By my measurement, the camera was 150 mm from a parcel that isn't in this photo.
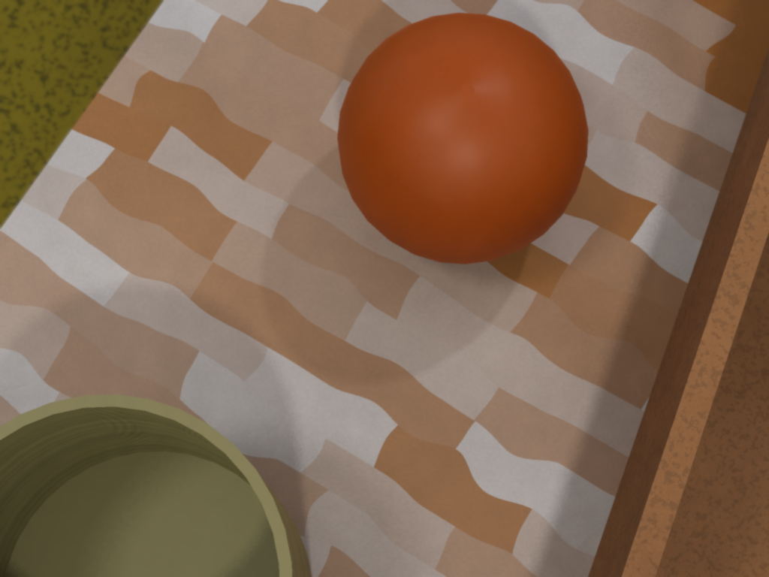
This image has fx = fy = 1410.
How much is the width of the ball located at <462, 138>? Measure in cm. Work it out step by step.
Depth ≈ 38.9 cm
Opposite edges: (339, 155), (585, 120)
Span in pixels = sqrt((585 - 339)^2 + (155 - 120)^2) = 248 px
Real span = depth * span in pixels / focal length = 38.9 * 248 / 1410 = 6.8 cm
